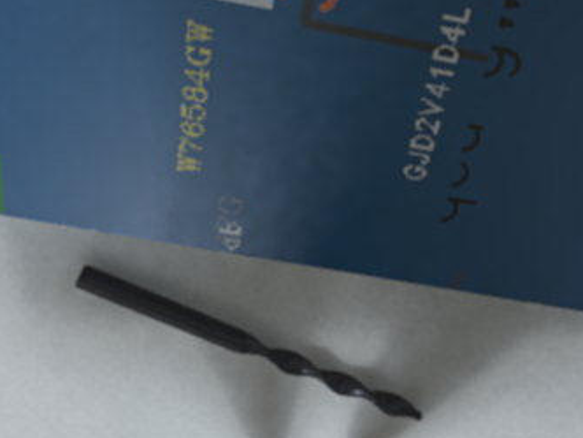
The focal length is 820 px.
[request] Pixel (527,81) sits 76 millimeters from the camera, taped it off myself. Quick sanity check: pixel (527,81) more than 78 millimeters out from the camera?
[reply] No.
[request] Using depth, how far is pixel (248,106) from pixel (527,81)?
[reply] 27 millimeters.
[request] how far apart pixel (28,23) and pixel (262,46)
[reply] 22 millimeters.
